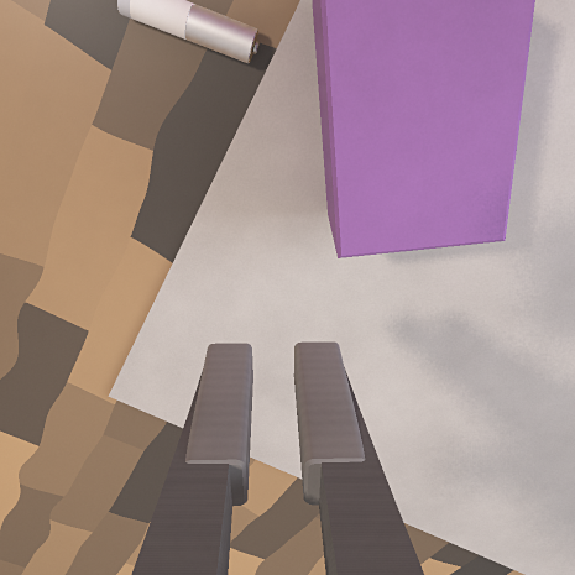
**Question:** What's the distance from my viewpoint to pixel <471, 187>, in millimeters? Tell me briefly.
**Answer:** Close to 122 mm.

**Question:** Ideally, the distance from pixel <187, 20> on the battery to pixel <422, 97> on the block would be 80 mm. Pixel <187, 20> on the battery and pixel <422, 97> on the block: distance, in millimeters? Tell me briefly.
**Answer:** It comes to 79 mm.

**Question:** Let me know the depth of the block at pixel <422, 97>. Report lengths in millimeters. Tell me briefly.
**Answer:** The depth is 112 mm.

